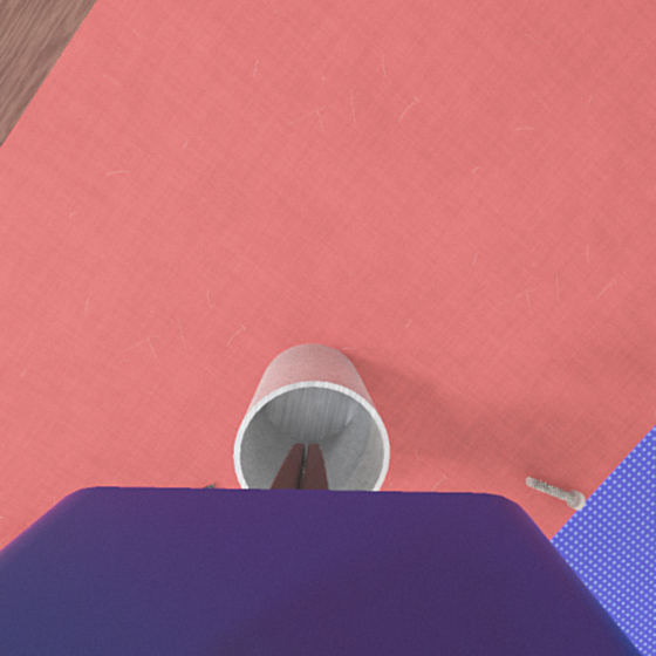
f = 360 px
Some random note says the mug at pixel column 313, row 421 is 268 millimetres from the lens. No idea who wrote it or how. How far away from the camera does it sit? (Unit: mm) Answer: approximately 298 millimetres
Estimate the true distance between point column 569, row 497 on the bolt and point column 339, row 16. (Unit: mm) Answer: approximately 426 millimetres
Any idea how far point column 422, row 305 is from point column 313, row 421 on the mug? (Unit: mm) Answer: approximately 131 millimetres
